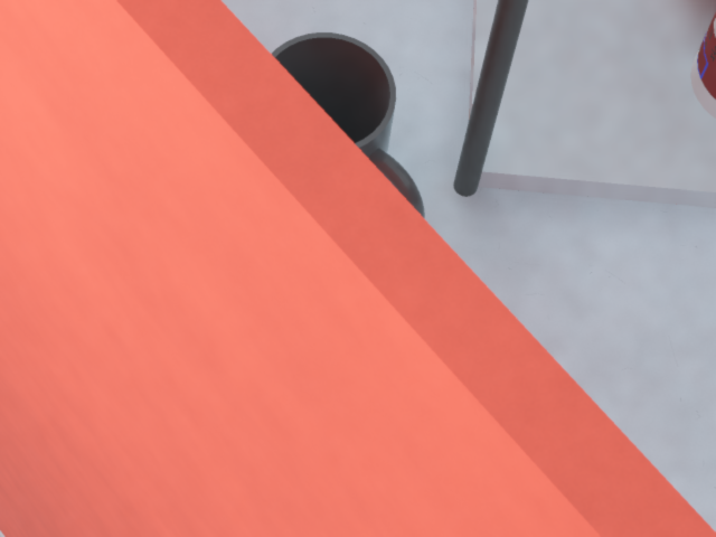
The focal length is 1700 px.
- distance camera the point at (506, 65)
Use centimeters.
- around 82cm
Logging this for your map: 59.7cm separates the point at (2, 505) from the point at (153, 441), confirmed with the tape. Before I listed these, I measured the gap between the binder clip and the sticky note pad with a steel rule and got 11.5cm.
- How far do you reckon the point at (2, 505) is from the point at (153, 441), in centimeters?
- 59.7cm
